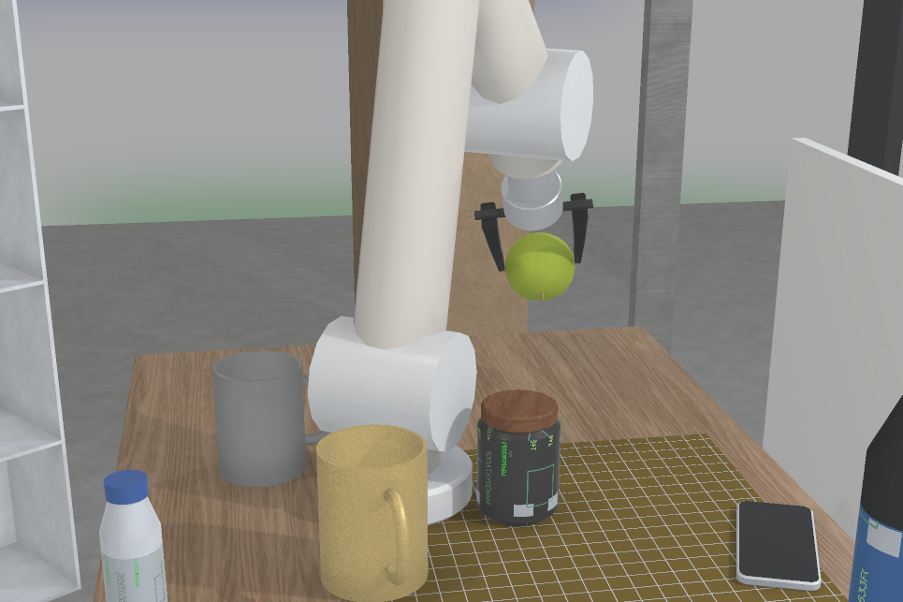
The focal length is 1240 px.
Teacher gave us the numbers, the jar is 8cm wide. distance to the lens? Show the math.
True span ≈ 8.0 cm (as stated)
Endpoints: (477, 457), (558, 458)
Apparent span = √((558 − 477)² + (458 − 457)²) = 81 px
Depth = focal length × true span ÷ apparent span = 1240 × 8.0 ÷ 81 = 122.5 cm
